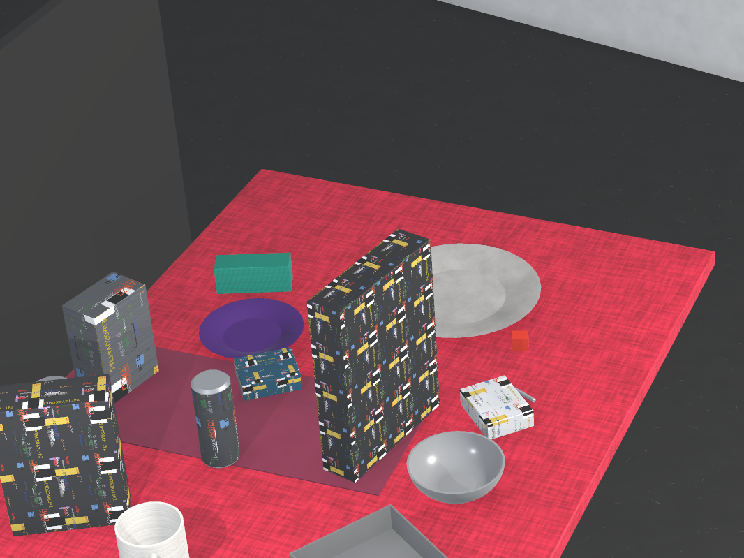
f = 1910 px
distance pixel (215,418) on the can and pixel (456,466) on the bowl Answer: 0.33 metres
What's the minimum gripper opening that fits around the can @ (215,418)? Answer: 0.05 metres
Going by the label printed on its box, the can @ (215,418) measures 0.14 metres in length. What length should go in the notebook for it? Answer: 0.14 metres
